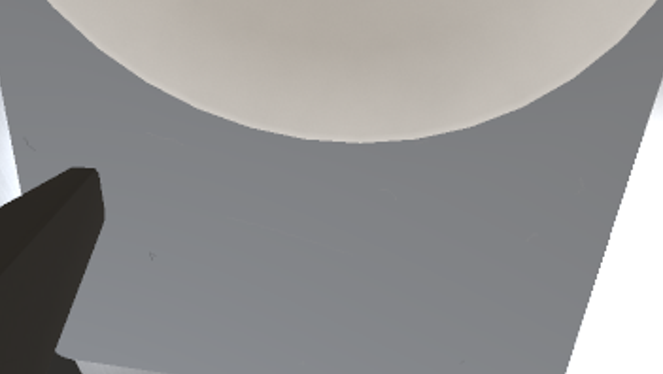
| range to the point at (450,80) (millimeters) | 262 |
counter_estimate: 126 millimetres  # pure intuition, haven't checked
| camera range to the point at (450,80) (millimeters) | 262 |
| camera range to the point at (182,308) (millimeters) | 375 |
